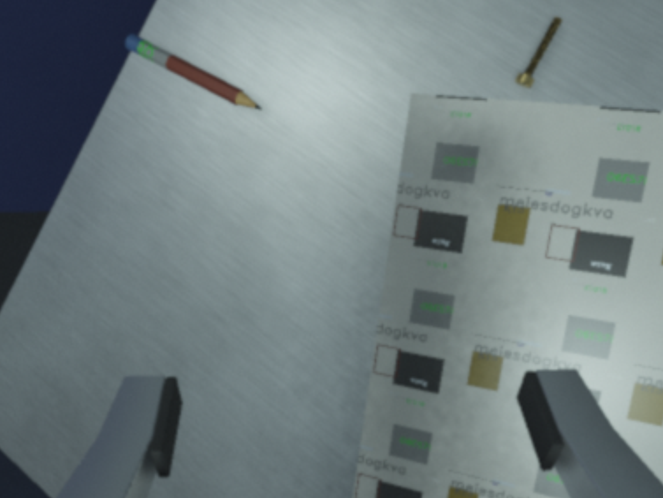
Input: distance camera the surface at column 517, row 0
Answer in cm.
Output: About 32.6cm
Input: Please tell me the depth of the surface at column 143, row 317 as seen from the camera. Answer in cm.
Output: About 40.5cm
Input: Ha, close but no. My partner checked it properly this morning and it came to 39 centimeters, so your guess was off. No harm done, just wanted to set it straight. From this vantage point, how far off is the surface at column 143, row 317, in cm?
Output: 39cm
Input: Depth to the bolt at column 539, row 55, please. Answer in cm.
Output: About 30.6cm
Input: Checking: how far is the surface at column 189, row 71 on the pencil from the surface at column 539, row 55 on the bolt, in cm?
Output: About 19.8cm
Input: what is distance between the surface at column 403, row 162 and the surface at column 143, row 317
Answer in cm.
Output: About 20cm
